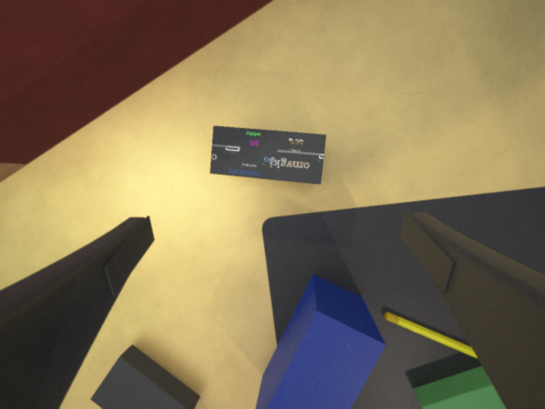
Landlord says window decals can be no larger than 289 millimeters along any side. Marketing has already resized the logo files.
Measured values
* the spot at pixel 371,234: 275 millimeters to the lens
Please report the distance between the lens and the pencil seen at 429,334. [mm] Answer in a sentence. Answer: The depth of the pencil seen at 429,334 is 270 millimeters.
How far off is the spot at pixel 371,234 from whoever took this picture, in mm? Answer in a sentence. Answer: The spot at pixel 371,234 is at a depth of 275 millimeters.
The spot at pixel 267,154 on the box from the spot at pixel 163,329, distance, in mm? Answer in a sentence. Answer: From the spot at pixel 267,154 on the box to the spot at pixel 163,329 it is 224 millimeters.
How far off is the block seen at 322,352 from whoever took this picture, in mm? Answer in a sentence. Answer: The distance from the camera to the block seen at 322,352 is 206 millimeters.
